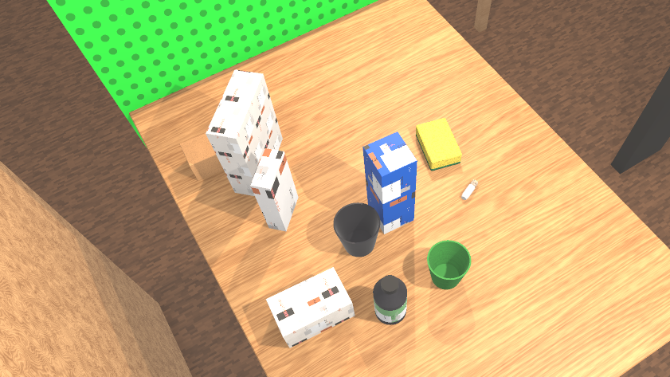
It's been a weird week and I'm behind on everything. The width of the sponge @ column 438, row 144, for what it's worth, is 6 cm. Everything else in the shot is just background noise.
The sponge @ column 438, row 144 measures 6 cm across.
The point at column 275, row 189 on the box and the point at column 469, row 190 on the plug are 32 cm apart.
